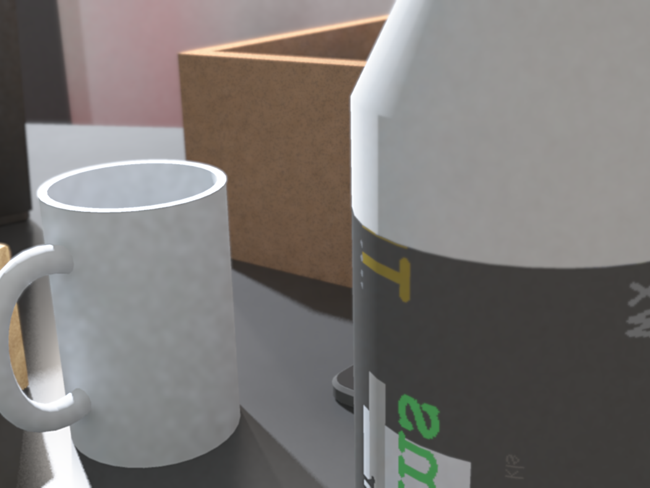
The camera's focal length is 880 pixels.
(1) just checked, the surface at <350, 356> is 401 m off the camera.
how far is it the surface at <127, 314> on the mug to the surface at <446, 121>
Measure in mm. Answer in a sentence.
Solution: My estimate is 186 millimeters.
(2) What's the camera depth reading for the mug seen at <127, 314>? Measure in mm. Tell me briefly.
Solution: 299 millimeters.
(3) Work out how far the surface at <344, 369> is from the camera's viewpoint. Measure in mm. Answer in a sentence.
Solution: Its depth is about 372 millimeters.
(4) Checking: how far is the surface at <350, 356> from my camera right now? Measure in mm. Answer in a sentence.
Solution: That 401 m doesn't fit this picture. I'd estimate 401 millimeters.
